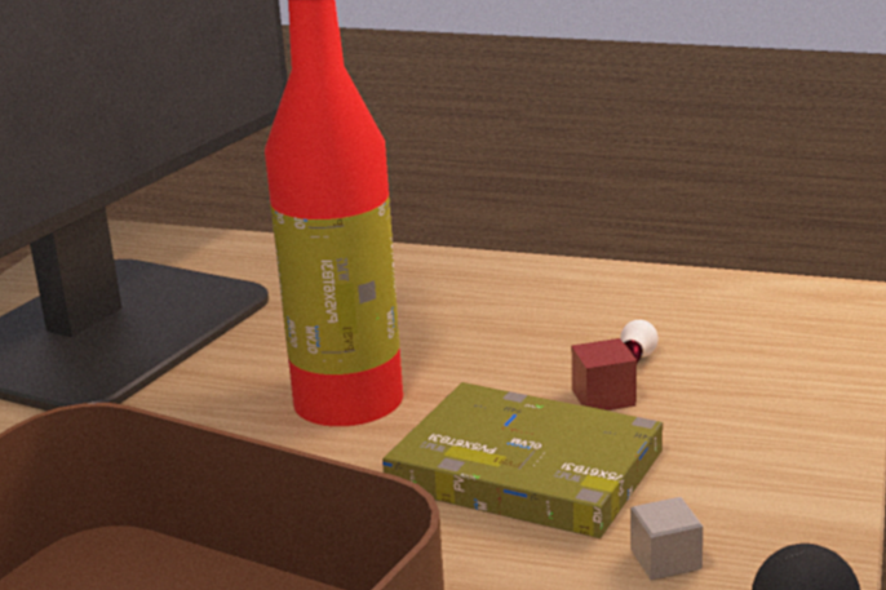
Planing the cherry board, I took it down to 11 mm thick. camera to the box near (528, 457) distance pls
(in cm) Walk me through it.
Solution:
Physical size ≈ 15.1 cm
Edges: (406, 435), (640, 482)
Size in pixels = √((640 − 406)² + (482 − 435)²) = 239 px
Focal length ≈ 1390 px
Depth = focal length × physical size ÷ size in pixels = 1390 × 15.1 ÷ 239 = 87.8 cm
